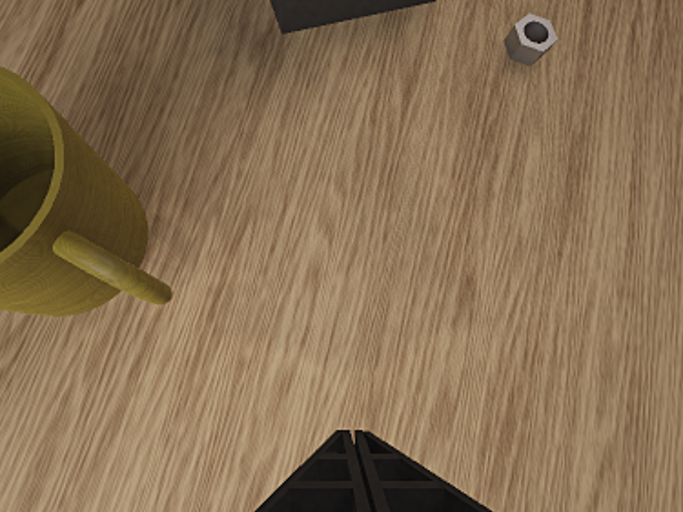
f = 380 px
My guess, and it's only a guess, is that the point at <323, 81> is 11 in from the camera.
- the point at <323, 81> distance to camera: 9.7 in.
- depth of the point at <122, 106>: 8.8 in.
